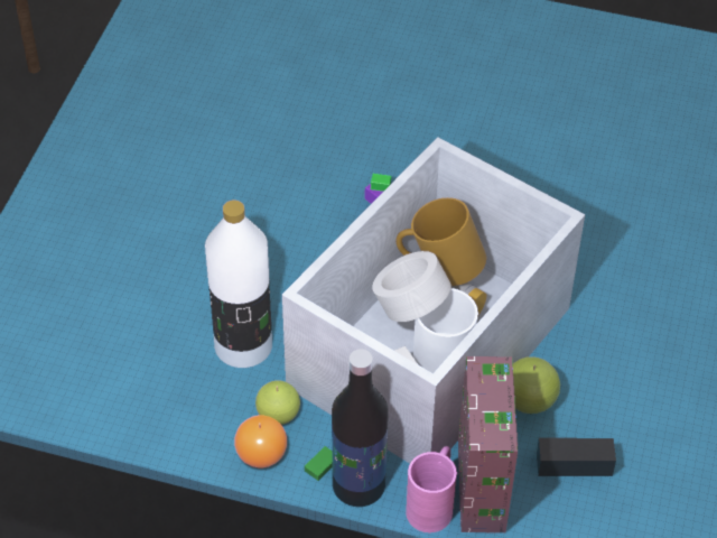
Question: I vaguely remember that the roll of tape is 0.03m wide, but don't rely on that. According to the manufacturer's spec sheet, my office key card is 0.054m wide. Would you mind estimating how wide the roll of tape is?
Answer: 0.1m.

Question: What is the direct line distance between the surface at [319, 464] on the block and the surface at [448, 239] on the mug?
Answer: 0.38m.

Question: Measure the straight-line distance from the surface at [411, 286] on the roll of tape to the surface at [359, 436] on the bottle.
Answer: 0.28m.

